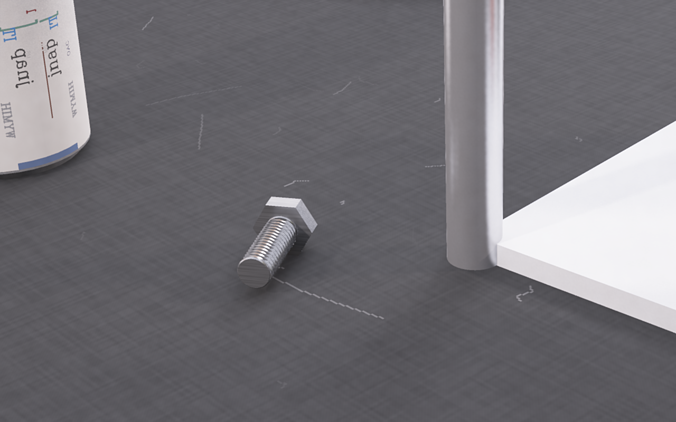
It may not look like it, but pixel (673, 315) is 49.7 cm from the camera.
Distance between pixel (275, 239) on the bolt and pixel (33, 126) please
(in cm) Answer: 14.8 cm
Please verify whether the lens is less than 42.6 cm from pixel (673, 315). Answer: no
